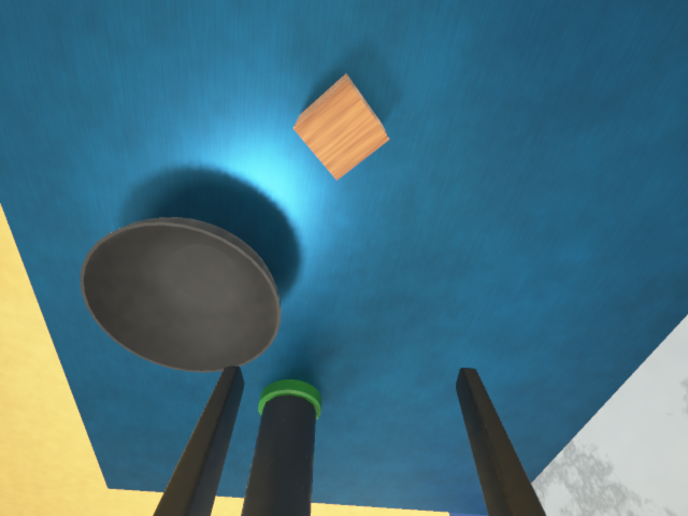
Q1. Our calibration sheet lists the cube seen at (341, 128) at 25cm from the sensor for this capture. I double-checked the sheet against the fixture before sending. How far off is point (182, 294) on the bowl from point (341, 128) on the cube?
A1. 25.8cm.

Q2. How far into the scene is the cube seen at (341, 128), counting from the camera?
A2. 25cm.

